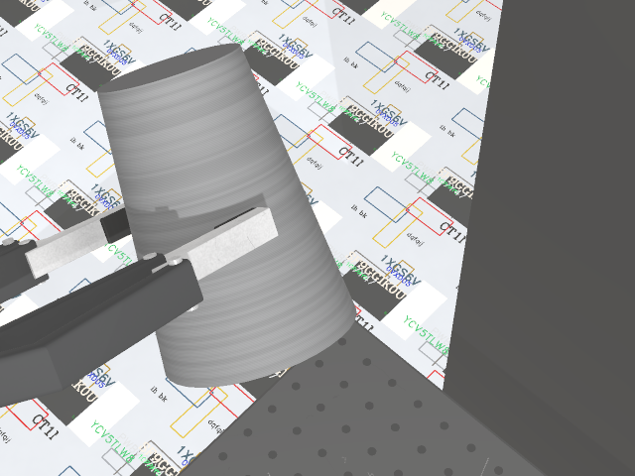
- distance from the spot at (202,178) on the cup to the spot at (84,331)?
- Roughly 9.5 cm
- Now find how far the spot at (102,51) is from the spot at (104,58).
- Roughly 1.6 cm
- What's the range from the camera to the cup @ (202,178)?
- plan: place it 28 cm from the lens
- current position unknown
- Roughly 43.6 cm
